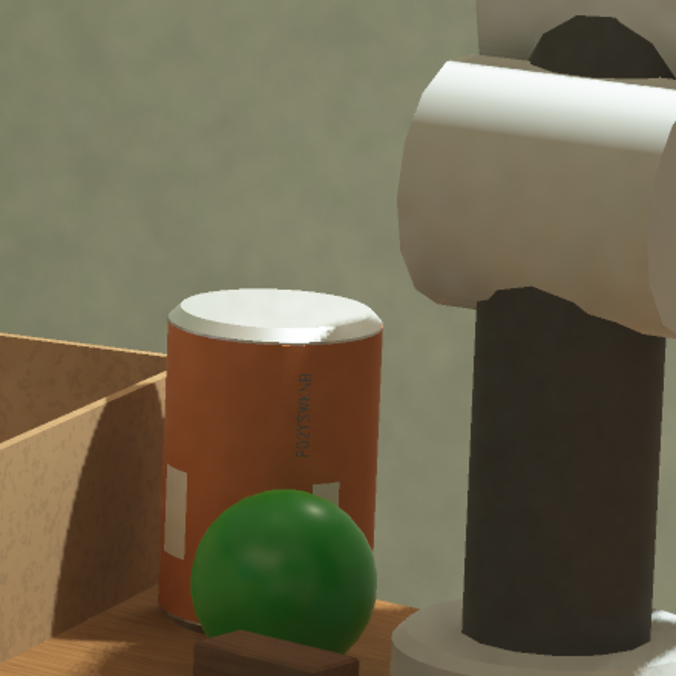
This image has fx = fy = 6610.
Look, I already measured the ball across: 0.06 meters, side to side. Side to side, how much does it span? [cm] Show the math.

Real size = 6.0 cm (given)
Answer: 6.0 cm
